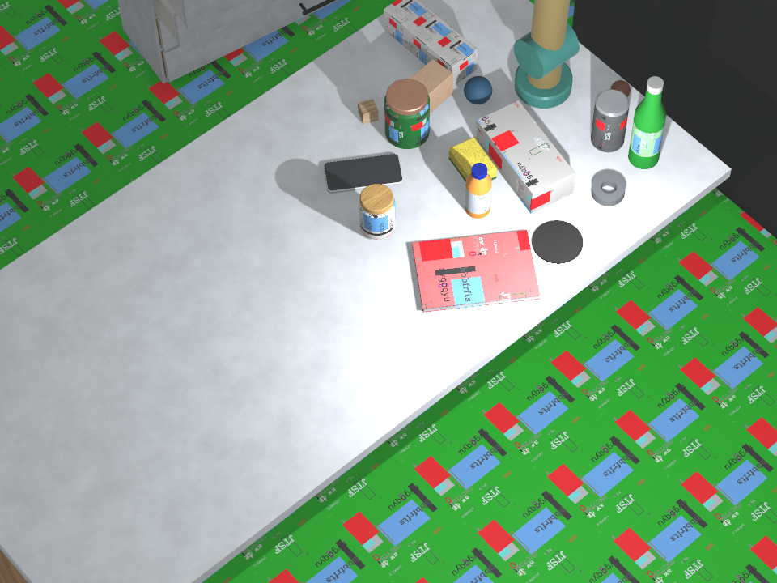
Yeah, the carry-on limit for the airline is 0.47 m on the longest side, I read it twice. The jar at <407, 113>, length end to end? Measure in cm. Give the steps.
Depth ≈ 386.6 cm
Endpoints: (407, 78), (407, 148)
Apparent span = 148 - 78 = 70 px
Focal length ≈ 1990 px
Physical span = depth * apparent span / focal length = 386.6 * 70 / 1990 = 13.6 cm
